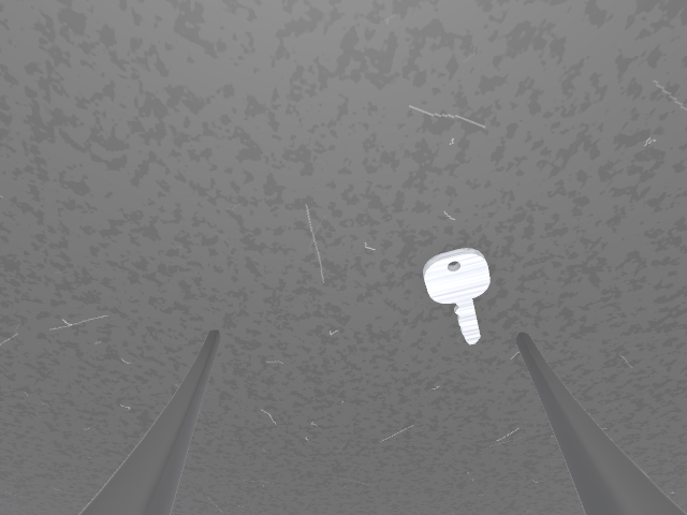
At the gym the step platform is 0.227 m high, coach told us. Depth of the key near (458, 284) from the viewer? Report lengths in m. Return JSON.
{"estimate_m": 0.117}
